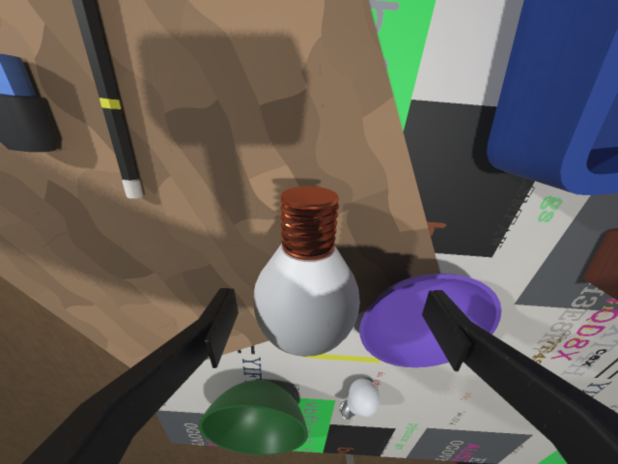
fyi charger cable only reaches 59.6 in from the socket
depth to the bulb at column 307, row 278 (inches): 3.8
